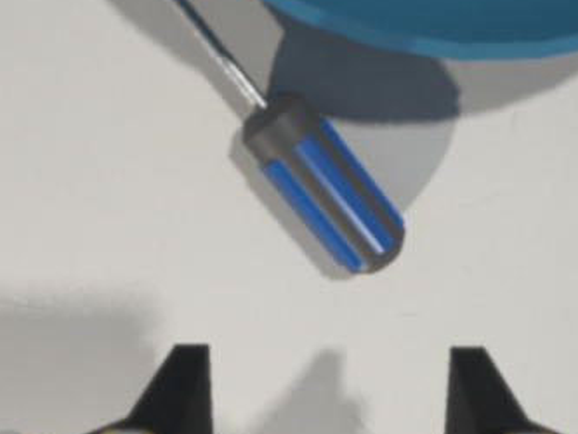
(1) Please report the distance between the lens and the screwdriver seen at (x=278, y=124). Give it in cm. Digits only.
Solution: 15.1
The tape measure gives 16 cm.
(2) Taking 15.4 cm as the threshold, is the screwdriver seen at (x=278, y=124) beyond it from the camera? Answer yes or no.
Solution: Yes
